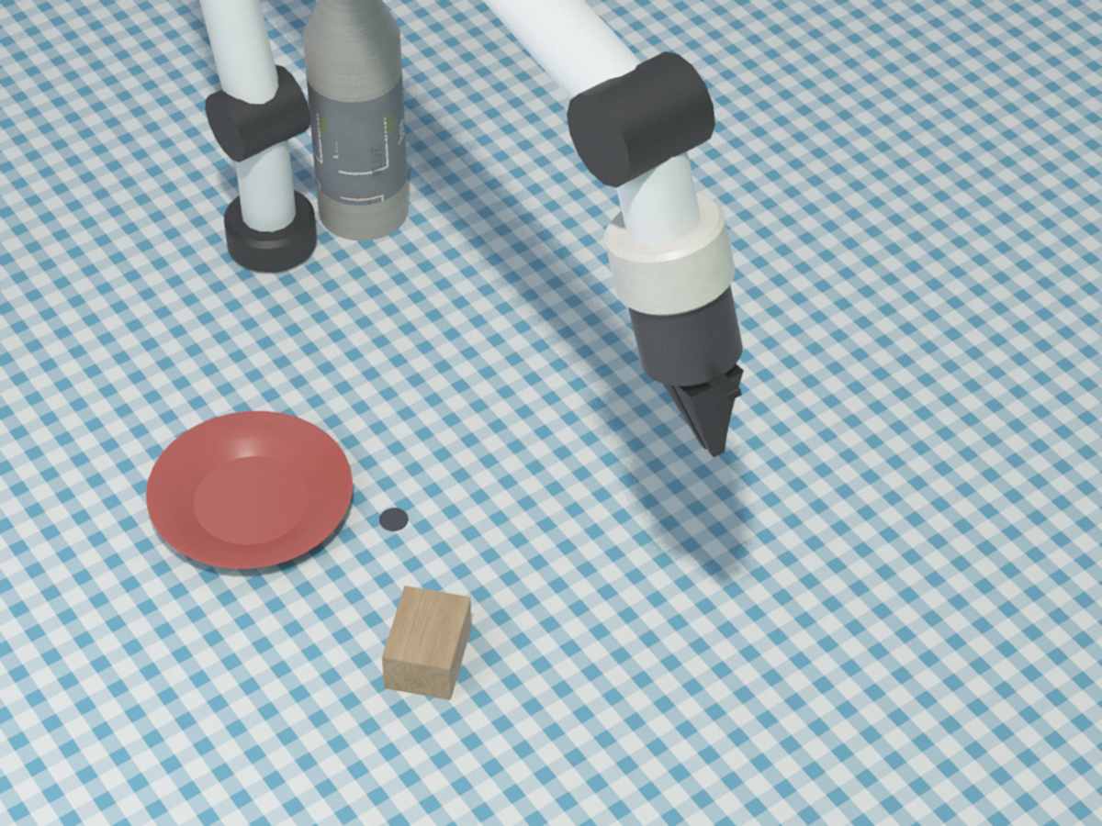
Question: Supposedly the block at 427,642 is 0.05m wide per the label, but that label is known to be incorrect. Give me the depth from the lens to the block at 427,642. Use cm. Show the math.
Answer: Actual size ≈ 5.4 cm
Edges: (388, 635), (465, 649)
Size in the image = √((465 - 388)² + (649 - 635)²) = 78 px
Focal length ≈ 2280 px
Distance from the camera = focal length × actual size / size in the image = 2280 × 5.4 / 78 = 157.8 cm
